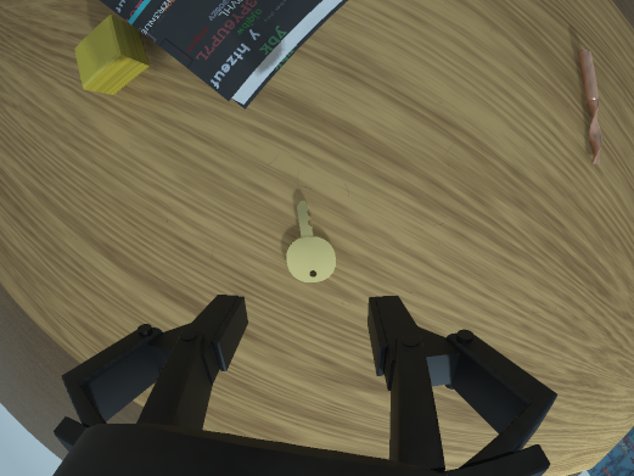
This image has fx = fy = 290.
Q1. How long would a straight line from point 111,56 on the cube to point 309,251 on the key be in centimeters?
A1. Roughly 14.9 cm

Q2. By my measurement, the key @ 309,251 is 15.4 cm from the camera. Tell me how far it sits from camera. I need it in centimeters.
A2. 15.4 cm

